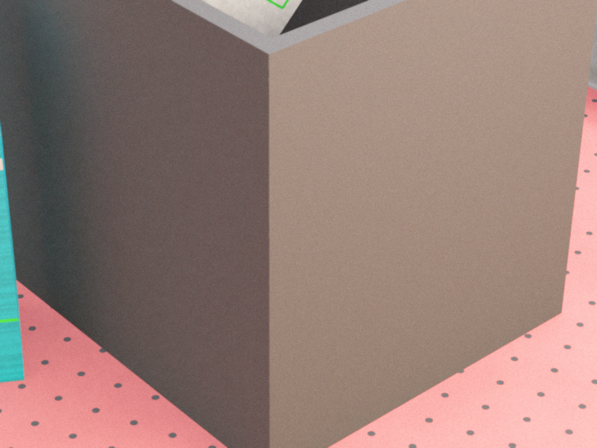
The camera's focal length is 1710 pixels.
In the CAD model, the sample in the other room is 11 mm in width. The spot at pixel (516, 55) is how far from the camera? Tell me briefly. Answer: Approximately 770 mm.
